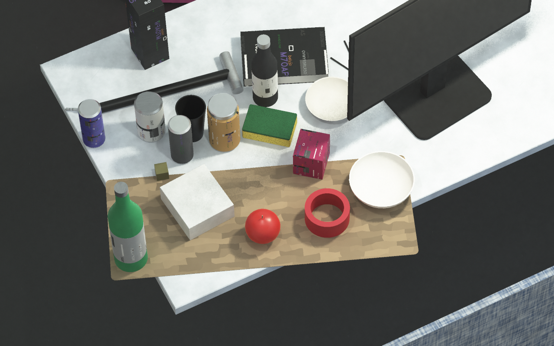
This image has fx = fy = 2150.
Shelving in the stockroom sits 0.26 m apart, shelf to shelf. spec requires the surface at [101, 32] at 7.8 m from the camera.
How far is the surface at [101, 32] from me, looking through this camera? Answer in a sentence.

I'd say 6 m.

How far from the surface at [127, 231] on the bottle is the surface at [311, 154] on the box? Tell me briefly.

~0.49 m

